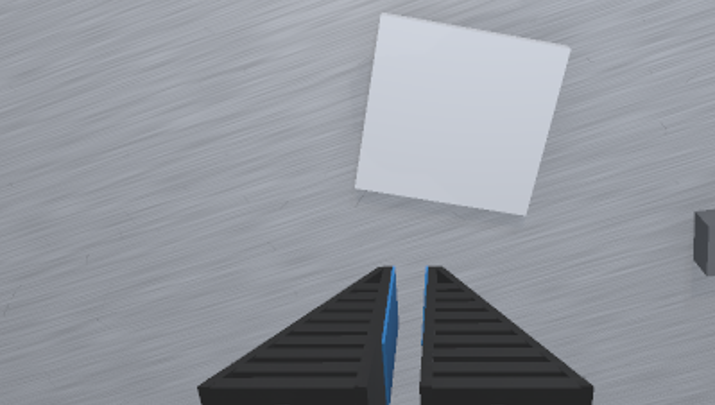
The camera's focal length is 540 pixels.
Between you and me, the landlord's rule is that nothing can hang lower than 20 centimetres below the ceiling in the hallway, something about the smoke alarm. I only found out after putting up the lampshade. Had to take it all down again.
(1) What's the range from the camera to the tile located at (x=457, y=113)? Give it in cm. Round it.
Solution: Roughly 27 centimetres.
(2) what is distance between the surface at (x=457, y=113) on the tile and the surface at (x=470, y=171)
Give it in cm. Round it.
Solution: Approximately 3 centimetres.
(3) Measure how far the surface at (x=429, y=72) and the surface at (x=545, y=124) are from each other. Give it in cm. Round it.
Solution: Just about 7 centimetres.
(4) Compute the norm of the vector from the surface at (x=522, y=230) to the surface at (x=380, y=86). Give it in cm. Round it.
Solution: Straight line: 12 centimetres.
